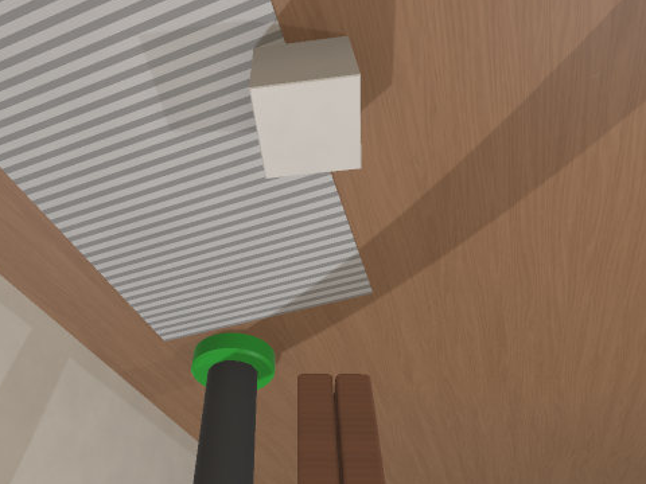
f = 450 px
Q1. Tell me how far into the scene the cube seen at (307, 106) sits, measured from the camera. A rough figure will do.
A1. Approx. 23 cm

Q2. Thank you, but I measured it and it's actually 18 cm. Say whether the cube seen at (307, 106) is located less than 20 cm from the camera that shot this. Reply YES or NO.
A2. YES

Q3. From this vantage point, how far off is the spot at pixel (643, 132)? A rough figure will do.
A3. Approx. 25 cm

